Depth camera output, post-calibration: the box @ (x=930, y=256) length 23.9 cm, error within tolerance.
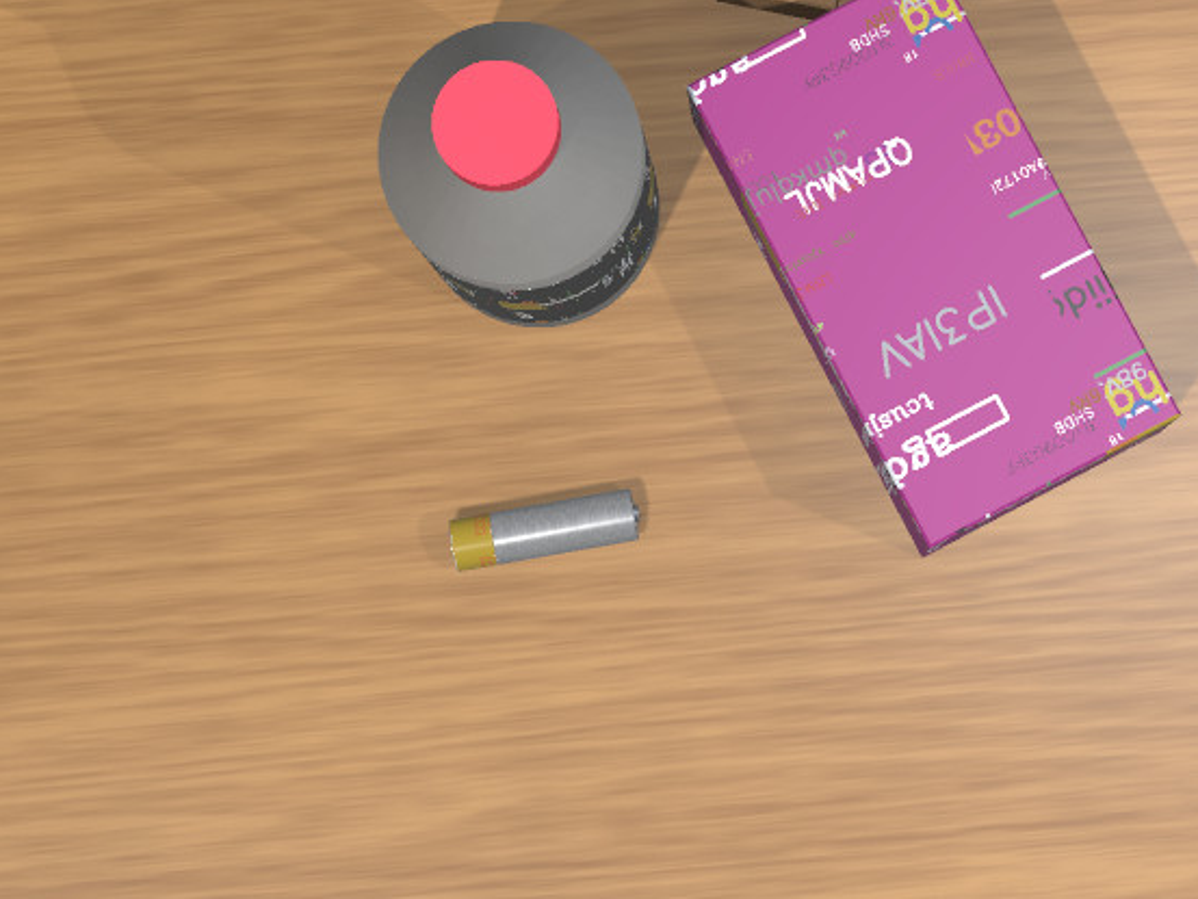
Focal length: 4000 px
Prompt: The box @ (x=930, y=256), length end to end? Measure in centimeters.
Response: 23.9 cm.

